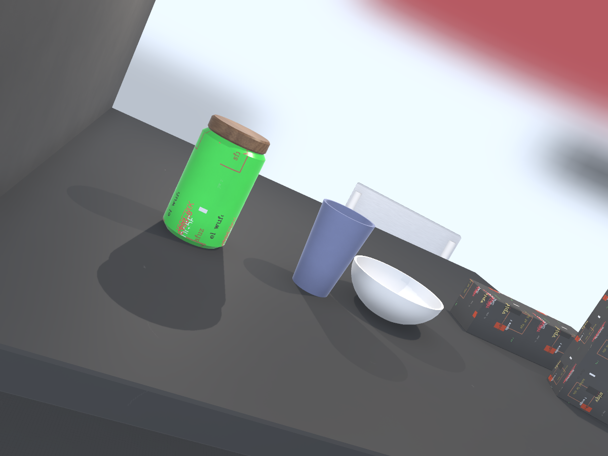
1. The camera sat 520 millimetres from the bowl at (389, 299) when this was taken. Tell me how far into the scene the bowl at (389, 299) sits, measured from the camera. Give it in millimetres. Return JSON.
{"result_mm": 520}
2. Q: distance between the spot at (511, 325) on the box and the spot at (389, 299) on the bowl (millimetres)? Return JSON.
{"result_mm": 238}
